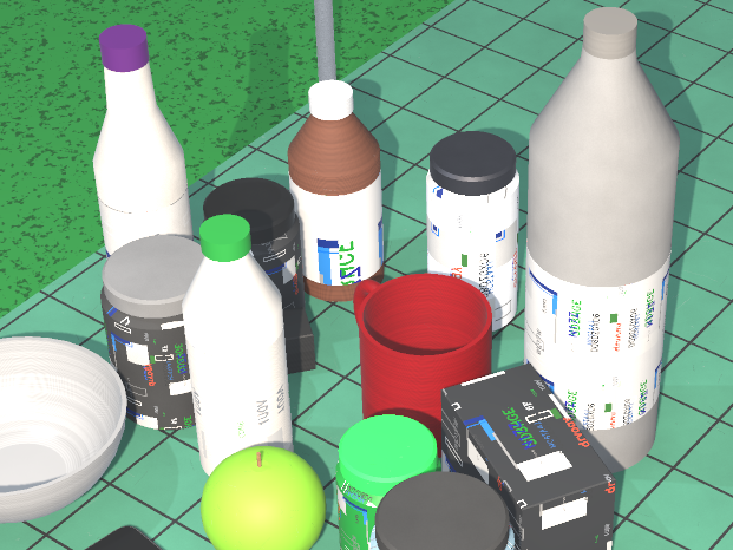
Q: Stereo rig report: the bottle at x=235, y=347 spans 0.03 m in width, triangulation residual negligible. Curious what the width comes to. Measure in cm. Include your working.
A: Physical size ≈ 3.0 cm, as given
Answer: 3.0 cm
